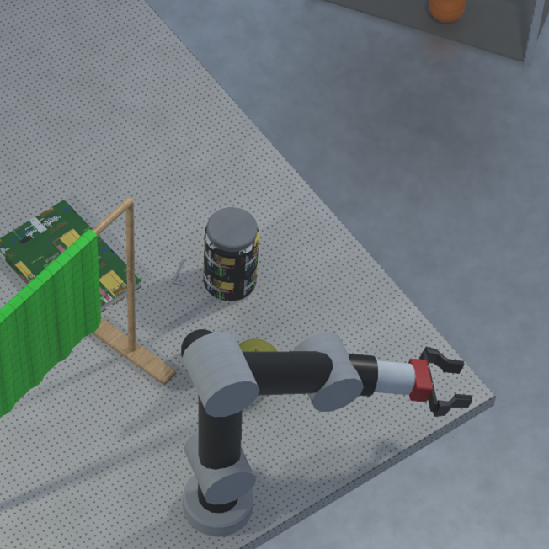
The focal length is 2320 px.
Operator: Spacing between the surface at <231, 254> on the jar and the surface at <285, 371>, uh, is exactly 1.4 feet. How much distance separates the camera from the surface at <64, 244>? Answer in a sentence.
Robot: It's 13.7 feet away.
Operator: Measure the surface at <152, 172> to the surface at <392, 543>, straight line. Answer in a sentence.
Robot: I get 3.8 feet.
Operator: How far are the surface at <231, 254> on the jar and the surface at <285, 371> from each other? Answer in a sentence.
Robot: It comes to 1.4 feet.
